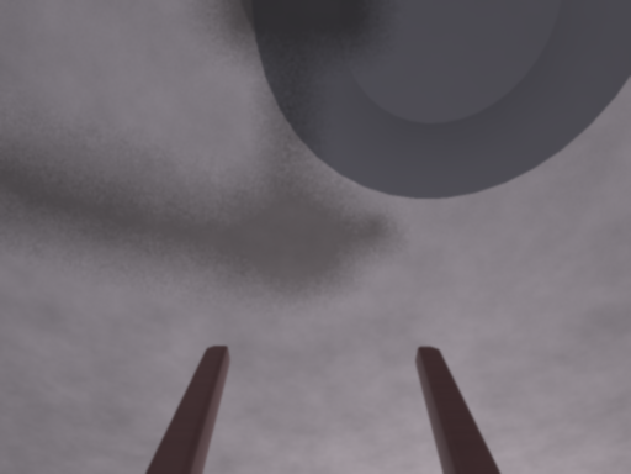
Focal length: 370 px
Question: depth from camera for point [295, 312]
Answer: 0.26 m

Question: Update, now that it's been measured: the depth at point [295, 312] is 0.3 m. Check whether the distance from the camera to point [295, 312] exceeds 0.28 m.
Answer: yes

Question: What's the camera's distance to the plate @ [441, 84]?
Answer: 0.21 m

